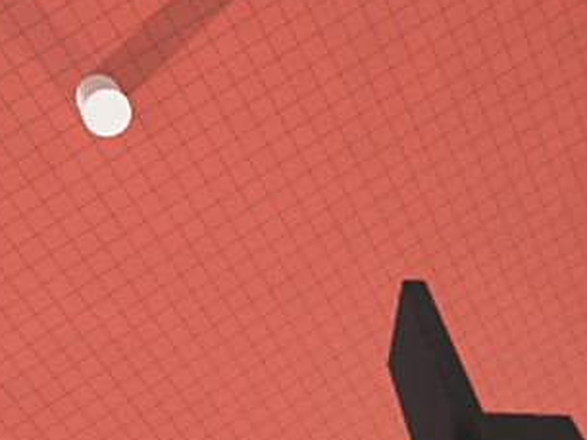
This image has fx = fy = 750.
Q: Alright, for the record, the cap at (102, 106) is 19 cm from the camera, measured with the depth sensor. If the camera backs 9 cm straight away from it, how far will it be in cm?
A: 28 cm
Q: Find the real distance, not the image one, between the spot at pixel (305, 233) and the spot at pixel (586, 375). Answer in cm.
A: 13.9 cm
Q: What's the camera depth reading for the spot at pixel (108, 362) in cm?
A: 24.3 cm
